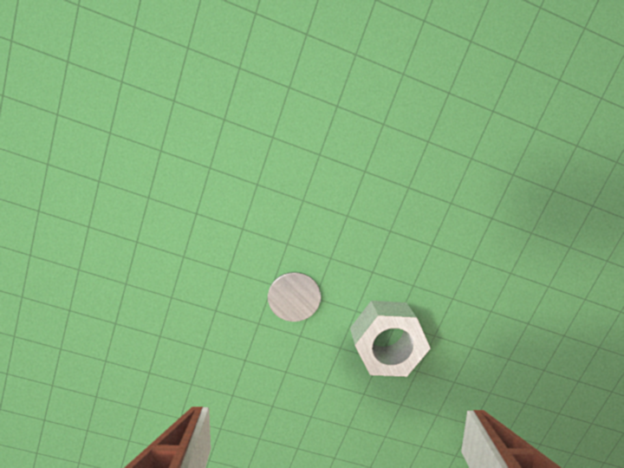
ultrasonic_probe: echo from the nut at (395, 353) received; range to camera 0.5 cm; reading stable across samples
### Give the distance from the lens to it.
Roughly 15.9 cm. The 0.5 cm figure must have the wrong number or unit.

